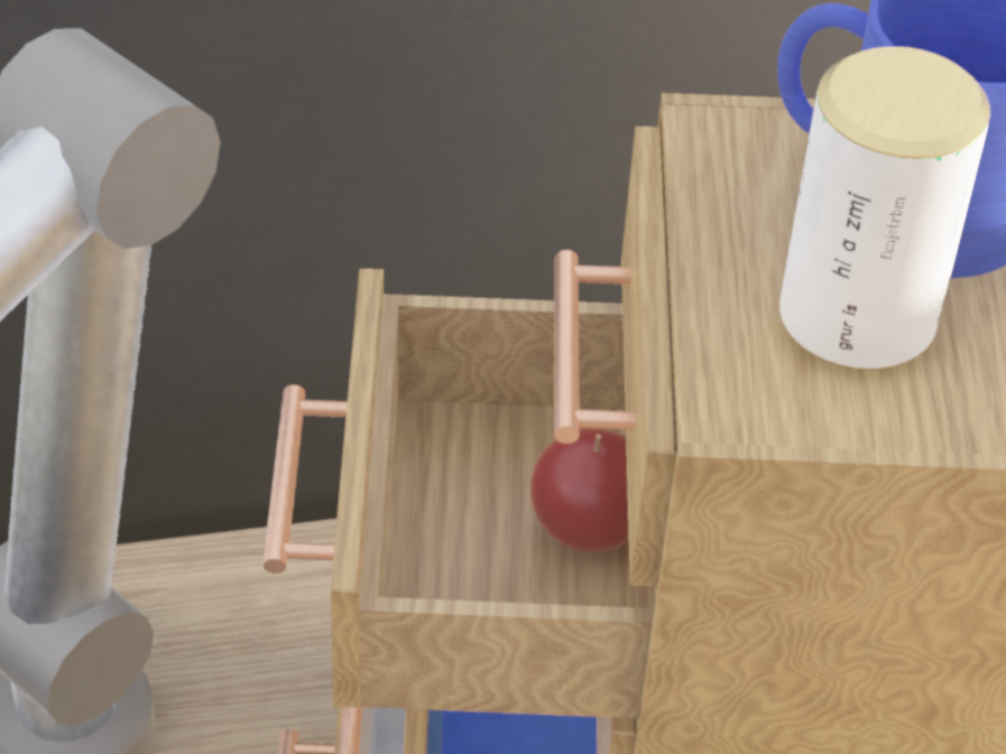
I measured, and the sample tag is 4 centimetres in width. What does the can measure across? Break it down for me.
Depth ≈ 89.5 cm
Opposite edges: (801, 188), (961, 228)
Size in the image = √((961 − 801)² + (228 − 188)²) = 165 px
Focal length ≈ 2270 px
Physical size = depth × size in the image ÷ focal length = 89.5 × 165 ÷ 2270 = 6.5 cm
